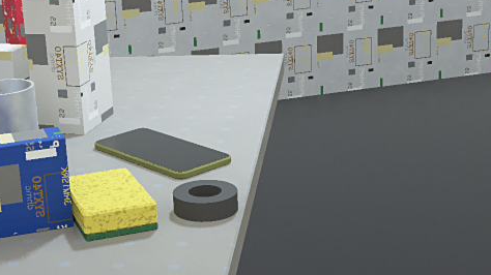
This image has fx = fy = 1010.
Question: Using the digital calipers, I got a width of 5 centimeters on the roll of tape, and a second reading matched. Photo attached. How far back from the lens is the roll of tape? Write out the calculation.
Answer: Actual size ≈ 5.0 cm (your figure)
Opposite edges: (173, 201), (237, 201)
Size in pixels = 237 − 173 = 64 px
Distance = focal length × actual size / size in pixels = 1010 × 5.0 / 64 = 78.9 cm
